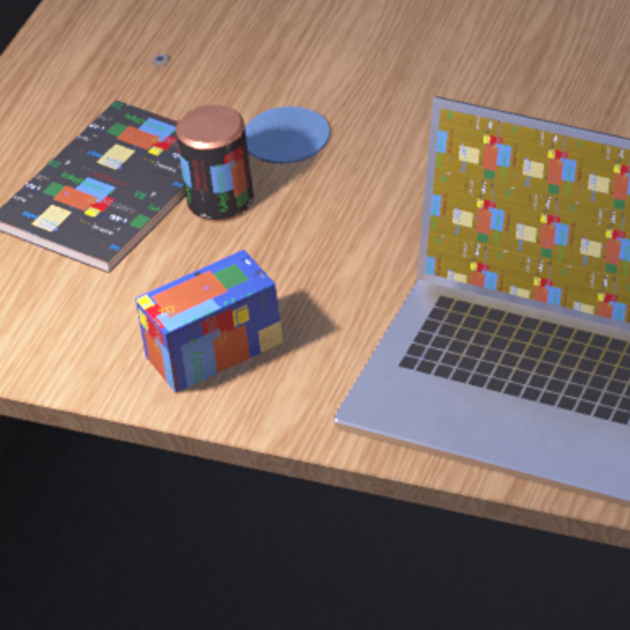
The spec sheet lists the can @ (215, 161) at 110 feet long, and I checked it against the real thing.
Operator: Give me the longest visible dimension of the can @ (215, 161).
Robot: 110 feet can't be right. It looks like about 0.4 feet.
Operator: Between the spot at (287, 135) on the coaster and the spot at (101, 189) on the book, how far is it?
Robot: 0.7 feet
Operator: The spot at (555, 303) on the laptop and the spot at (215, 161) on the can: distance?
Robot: 1.3 feet
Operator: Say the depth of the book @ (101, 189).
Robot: 9 feet
